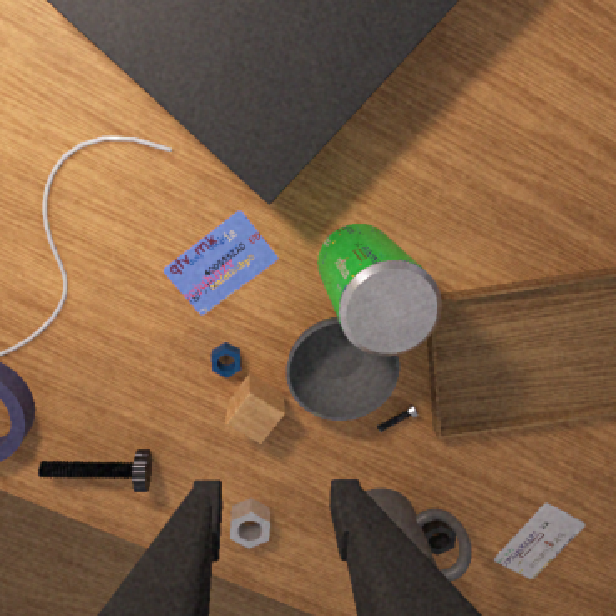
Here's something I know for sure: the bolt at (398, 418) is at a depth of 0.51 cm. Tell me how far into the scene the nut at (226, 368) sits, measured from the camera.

Looks like 0.473 m.

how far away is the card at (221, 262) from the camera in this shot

Roughly 0.443 m from the viewpoint.

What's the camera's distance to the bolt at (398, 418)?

Roughly 0.509 m. The 0.51 cm figure must have the wrong number or unit.

